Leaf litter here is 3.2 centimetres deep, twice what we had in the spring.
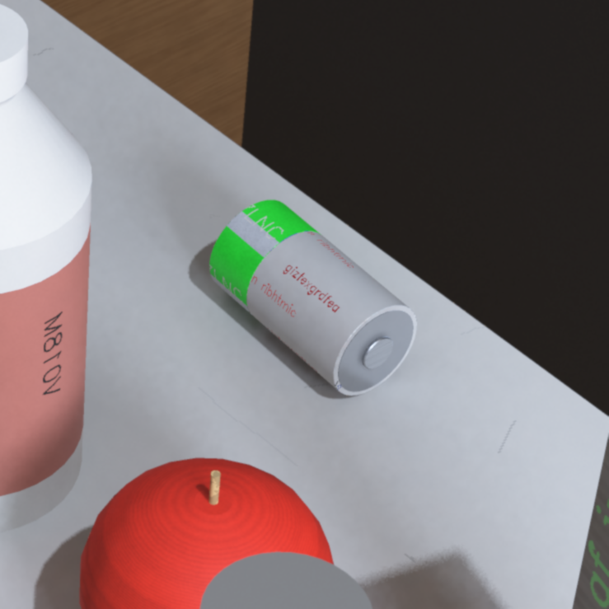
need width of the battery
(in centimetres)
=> roughly 3.3 centimetres
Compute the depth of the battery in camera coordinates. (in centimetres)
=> roughly 84.9 centimetres
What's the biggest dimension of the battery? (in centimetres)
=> roughly 6.9 centimetres
